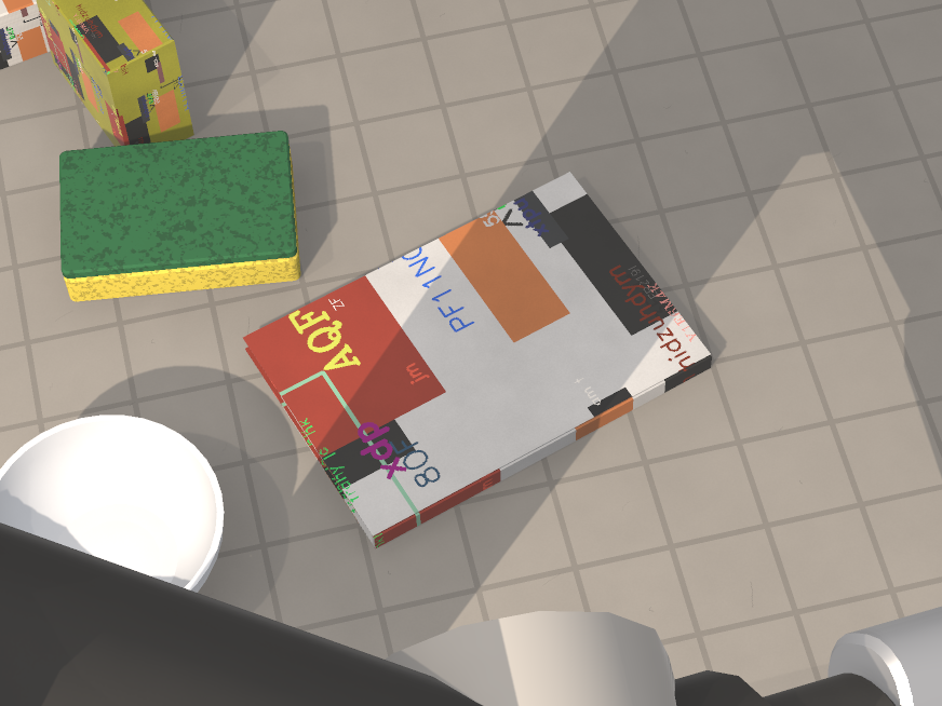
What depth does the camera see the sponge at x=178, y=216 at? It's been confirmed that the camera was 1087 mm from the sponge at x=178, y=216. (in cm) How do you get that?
Distance from the camera: about 108.7 cm (your figure)
Answer: 108.7 cm
